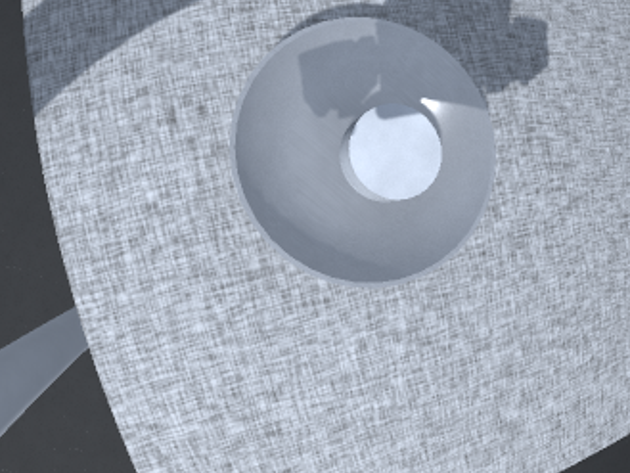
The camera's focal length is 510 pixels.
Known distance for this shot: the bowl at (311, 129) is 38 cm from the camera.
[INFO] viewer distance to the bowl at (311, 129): 38 cm
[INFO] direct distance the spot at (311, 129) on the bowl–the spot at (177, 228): 12.3 cm
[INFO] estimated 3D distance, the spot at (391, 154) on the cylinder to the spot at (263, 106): 9.8 cm
